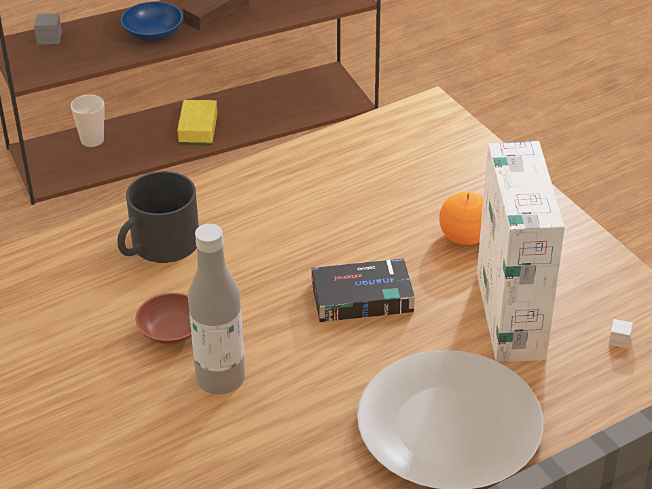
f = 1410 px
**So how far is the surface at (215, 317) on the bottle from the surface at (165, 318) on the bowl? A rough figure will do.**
Roughly 0.2 m in a straight line.

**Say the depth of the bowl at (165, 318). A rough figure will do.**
The camera is 1.8 m from the bowl at (165, 318).

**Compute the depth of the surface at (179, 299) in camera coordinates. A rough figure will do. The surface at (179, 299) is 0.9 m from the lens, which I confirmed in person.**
The answer is 0.9 m.

